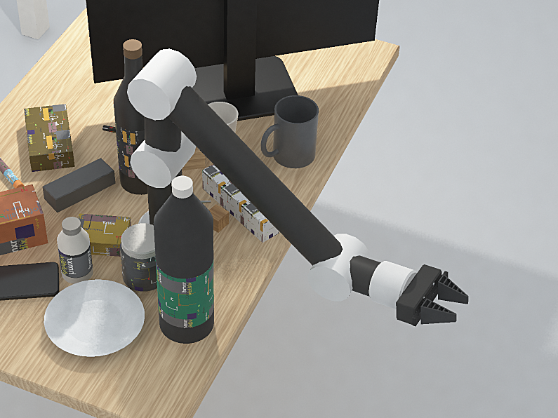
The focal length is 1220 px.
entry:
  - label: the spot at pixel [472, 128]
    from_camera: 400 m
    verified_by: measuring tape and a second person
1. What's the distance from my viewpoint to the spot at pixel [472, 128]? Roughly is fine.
That 400 m doesn't fit this picture. I'd estimate 3.3 m.
